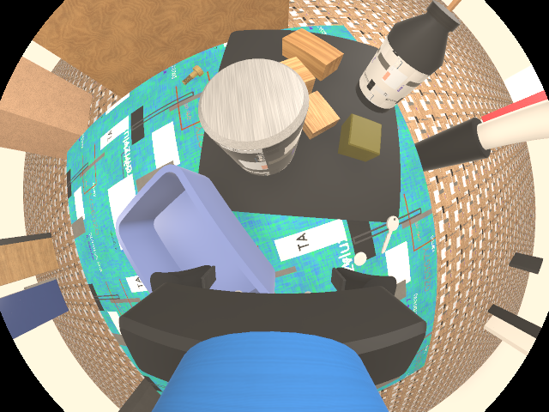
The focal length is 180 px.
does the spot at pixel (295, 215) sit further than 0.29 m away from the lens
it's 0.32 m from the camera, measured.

Yes.

